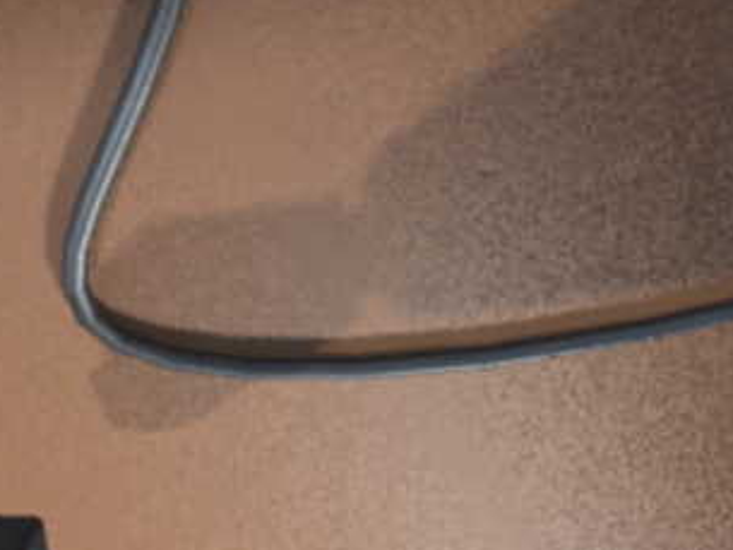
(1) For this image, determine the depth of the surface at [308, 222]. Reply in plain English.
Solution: About 12.3 cm from the camera.
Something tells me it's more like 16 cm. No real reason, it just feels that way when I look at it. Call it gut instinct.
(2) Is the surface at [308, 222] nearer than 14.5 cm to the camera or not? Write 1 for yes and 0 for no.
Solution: 1
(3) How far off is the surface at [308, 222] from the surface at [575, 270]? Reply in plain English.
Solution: ~4.4 cm
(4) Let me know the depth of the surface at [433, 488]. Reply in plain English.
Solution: Roughly 16.4 cm.
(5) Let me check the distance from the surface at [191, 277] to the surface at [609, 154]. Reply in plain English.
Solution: Roughly 6.1 cm.
